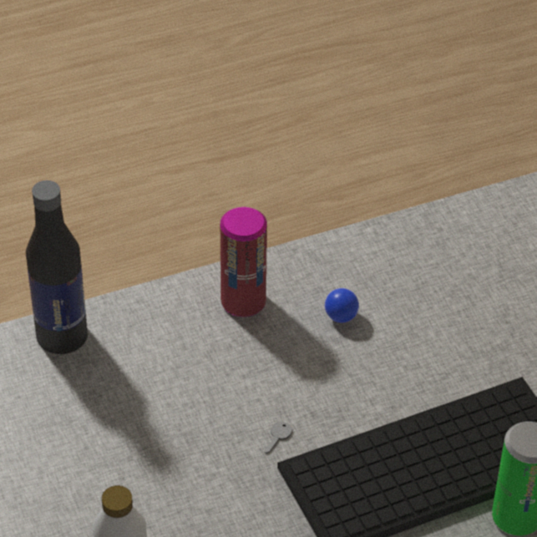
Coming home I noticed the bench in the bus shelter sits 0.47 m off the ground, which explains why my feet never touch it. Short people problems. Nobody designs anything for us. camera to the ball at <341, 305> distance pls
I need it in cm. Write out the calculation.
True span ≈ 3.8 cm
Endpoints: (325, 305), (358, 305)
Apparent span = 358 − 325 = 33 px
Focal length ≈ 1880 px
Distance from the camera = focal length × true span / apparent span = 1880 × 3.8 / 33 = 216.5 cm
